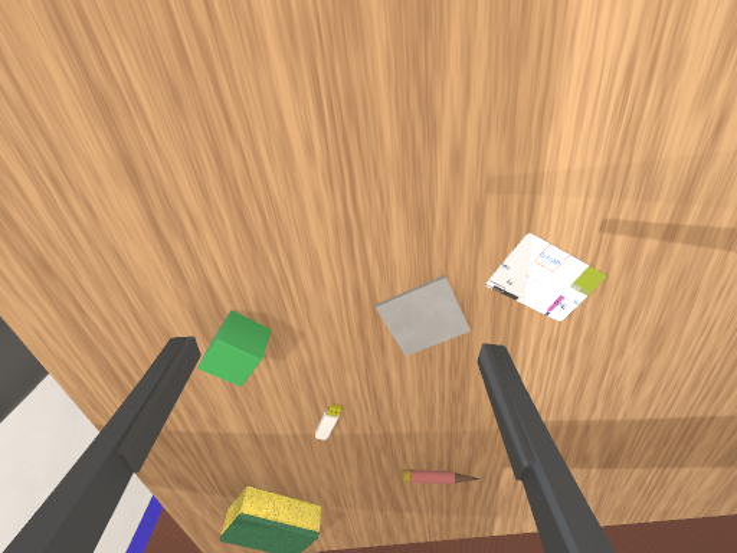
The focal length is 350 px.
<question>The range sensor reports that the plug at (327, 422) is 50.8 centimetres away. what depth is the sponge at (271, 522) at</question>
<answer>about 58.6 centimetres</answer>
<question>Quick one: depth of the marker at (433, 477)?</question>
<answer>about 58.8 centimetres</answer>
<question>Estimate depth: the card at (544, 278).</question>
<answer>about 40.2 centimetres</answer>
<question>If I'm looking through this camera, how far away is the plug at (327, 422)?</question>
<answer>50.8 centimetres</answer>
